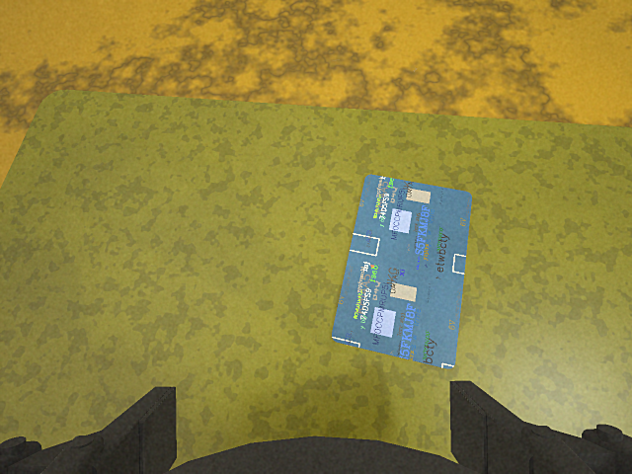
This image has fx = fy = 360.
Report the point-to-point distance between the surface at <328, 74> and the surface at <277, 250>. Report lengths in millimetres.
approx 112 mm

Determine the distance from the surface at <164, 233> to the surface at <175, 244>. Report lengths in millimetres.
Around 9 mm, point to point.

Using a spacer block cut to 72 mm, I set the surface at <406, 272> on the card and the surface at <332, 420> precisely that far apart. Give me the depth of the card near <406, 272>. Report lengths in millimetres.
The camera is 167 mm from the card near <406, 272>.

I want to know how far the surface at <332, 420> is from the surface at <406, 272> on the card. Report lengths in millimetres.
The stated value is 72 mm.

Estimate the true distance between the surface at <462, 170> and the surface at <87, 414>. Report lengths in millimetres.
Straight line: 209 mm.

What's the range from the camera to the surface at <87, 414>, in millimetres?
154 mm from the camera.

